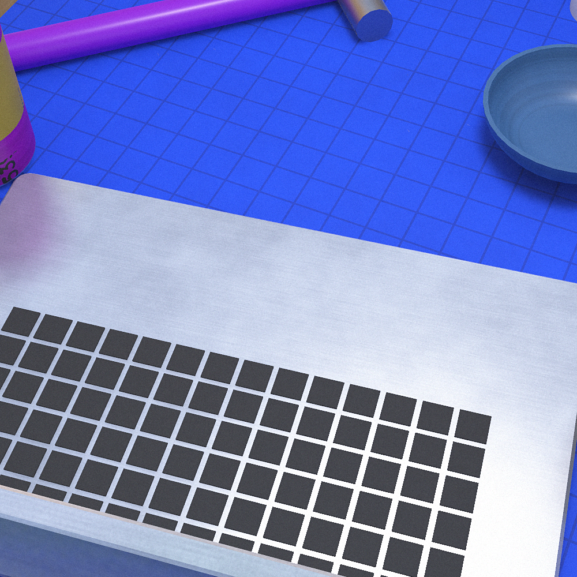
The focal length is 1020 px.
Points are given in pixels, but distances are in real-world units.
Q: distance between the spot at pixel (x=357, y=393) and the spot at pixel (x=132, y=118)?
25.9cm
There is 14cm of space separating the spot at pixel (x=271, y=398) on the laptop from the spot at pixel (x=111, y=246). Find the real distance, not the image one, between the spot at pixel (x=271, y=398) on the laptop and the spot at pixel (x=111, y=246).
14cm
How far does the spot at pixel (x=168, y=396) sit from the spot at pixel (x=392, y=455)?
11.8cm
